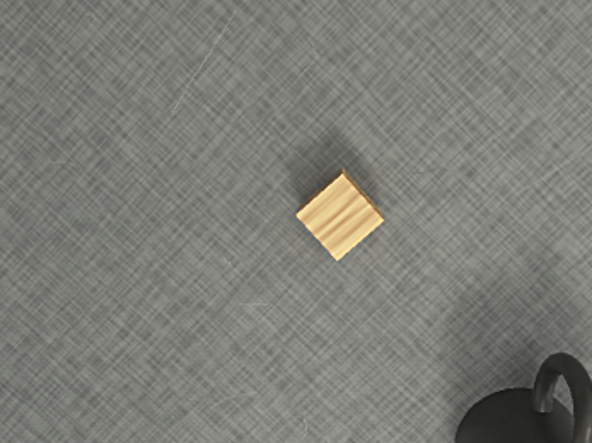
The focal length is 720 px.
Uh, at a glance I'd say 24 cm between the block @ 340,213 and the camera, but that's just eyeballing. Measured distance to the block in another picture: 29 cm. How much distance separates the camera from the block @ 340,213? ~33.5 cm.
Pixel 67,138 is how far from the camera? ~36.6 cm.
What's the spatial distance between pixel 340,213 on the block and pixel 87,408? ~17.6 cm.
